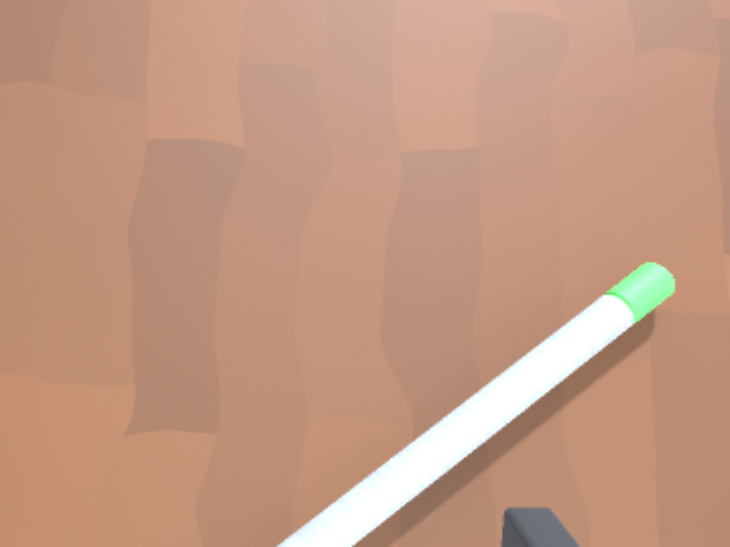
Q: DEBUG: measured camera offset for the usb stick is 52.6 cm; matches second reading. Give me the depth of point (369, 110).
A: 18.3 cm, roughly.
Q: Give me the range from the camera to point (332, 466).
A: It's roughly 15.7 cm from the lens.
